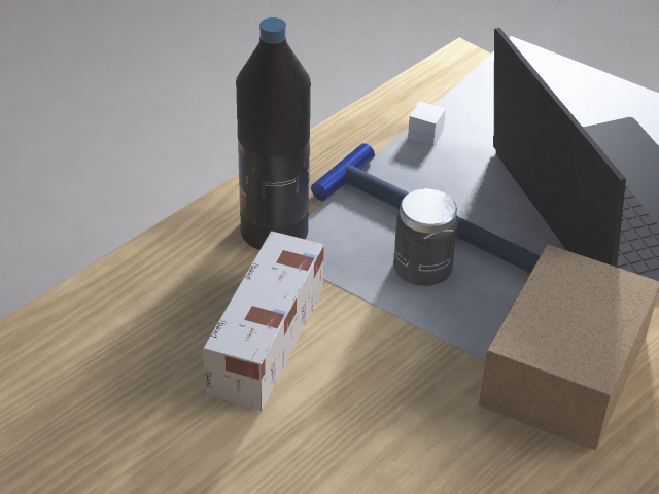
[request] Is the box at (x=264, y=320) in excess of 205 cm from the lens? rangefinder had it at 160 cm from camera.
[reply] nope
